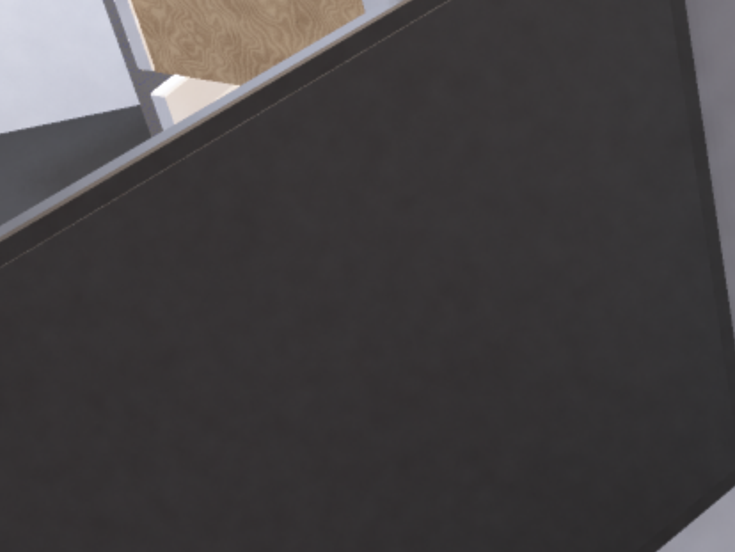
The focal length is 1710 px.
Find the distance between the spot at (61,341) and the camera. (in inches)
Somewhere near 22.6 inches.
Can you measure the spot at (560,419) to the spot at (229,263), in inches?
I get 8.1 inches.
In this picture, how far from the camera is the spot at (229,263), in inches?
Depth: 23.9 inches.
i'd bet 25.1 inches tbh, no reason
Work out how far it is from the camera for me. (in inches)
23.9 inches.
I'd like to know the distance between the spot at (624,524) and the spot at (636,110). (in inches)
The distance is about 8.1 inches.
